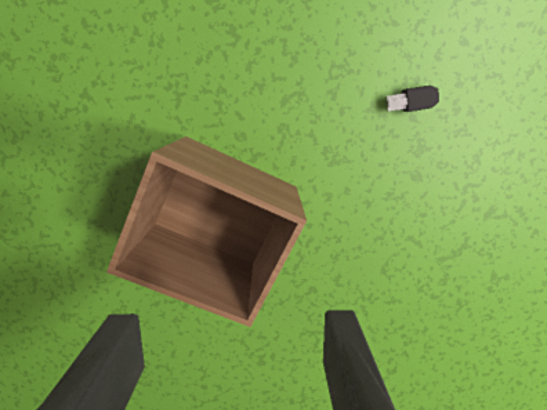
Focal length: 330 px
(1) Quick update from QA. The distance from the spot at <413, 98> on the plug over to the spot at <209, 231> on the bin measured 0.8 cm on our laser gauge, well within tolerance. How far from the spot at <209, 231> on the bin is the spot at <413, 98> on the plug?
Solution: 0.8 cm can't be right. It looks like about 20.3 cm.
